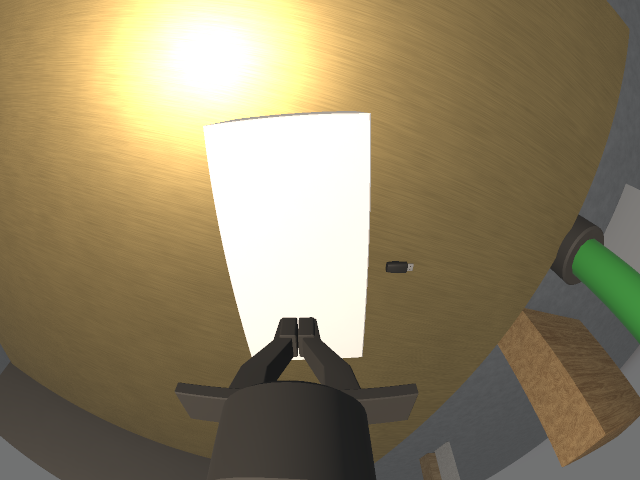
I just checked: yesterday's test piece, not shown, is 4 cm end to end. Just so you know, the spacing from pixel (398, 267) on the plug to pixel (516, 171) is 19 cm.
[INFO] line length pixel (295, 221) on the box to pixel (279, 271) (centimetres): 4.7
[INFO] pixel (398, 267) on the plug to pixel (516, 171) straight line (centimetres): 19
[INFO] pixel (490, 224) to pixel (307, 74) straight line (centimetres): 27.4
